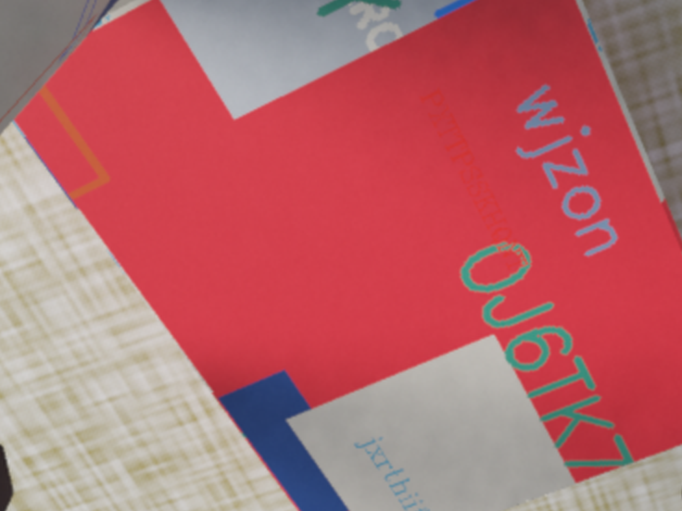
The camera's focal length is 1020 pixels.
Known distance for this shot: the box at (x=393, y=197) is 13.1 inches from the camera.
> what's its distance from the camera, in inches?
13.1 inches
